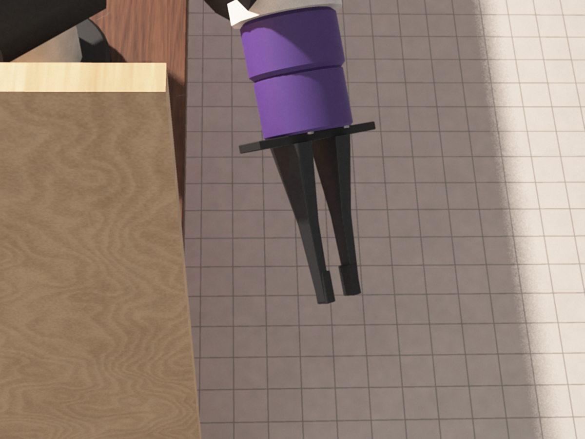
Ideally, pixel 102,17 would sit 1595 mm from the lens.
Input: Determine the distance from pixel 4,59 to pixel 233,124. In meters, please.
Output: 1.017
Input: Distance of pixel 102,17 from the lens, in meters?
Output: 1.161
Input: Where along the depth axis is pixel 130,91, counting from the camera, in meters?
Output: 0.601
